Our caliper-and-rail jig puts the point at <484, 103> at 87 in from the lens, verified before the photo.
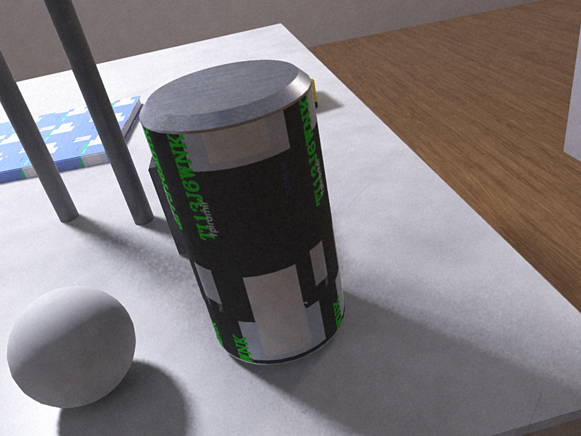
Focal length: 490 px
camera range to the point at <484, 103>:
87 in
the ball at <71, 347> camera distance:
7.7 in
